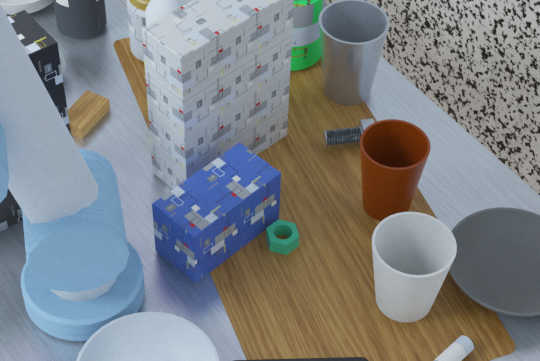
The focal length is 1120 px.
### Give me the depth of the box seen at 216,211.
about 114.3 centimetres

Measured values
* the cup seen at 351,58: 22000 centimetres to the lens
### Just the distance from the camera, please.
Roughly 129.8 centimetres. The 22000 centimetres figure must have the wrong number or unit.

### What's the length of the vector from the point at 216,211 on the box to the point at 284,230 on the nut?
about 10.6 centimetres

